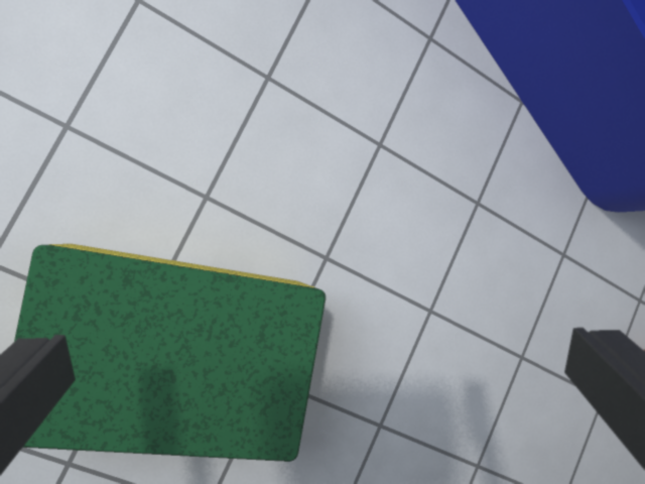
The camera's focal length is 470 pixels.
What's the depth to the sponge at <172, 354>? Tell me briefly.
Looks like 13.7 cm.
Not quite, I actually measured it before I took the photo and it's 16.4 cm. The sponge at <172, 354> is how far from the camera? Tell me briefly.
16.4 cm.
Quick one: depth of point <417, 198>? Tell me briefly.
The camera is 23.5 cm from point <417, 198>.
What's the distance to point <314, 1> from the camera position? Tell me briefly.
The depth is 22 cm.
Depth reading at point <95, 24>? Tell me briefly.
That's 19.4 cm.
